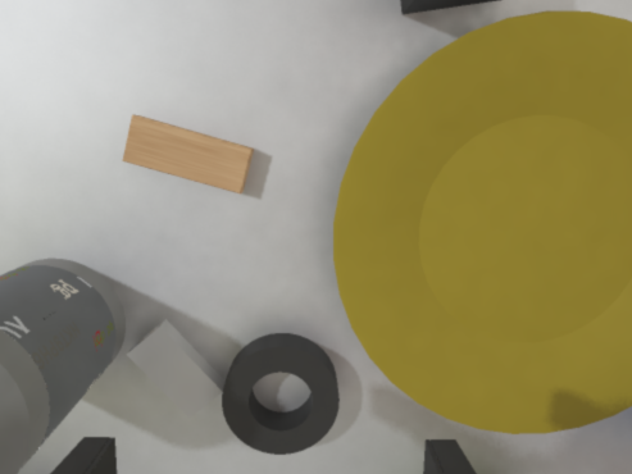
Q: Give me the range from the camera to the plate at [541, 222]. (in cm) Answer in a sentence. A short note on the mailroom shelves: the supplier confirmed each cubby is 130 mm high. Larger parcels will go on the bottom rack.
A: It's about 26.9 centimeters away.
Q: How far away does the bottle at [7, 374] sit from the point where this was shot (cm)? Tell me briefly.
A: 17.7 centimeters, roughly.
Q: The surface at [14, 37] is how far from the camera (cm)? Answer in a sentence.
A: I'd say 25.2 centimeters.
